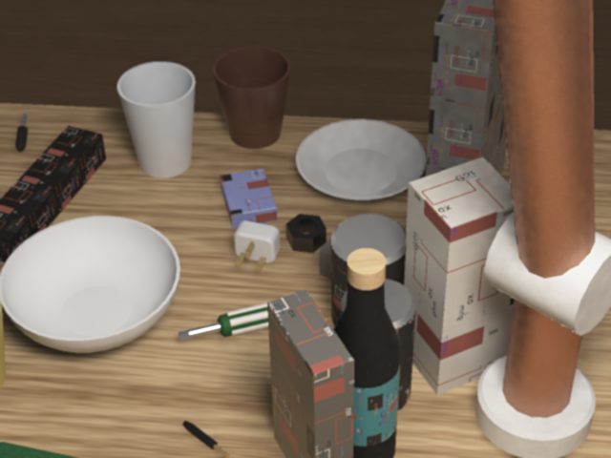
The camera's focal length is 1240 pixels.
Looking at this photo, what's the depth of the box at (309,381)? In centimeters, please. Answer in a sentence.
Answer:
I'd say 96.9 centimeters.
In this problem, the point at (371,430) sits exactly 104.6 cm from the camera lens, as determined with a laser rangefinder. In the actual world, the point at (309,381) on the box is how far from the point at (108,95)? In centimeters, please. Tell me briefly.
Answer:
203.6 centimeters
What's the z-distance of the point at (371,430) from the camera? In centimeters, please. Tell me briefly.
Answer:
According to the information above, 104.6 centimeters.
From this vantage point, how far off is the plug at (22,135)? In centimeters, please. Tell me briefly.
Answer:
144.4 centimeters.
